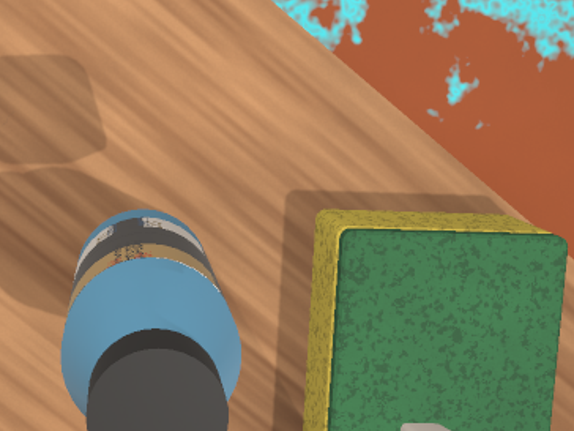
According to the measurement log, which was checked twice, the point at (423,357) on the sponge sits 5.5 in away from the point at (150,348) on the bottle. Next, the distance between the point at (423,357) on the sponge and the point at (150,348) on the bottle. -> 5.5 in
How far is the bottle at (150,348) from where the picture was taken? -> 8 in
